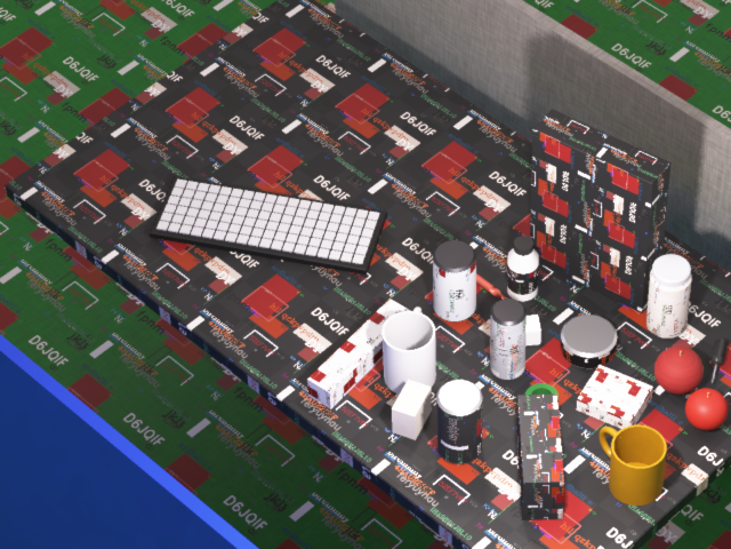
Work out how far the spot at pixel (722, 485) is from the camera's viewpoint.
Roughly 13.9 feet

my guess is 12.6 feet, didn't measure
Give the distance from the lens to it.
Roughly 13.9 feet

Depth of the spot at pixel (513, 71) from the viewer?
Roughly 13.3 feet

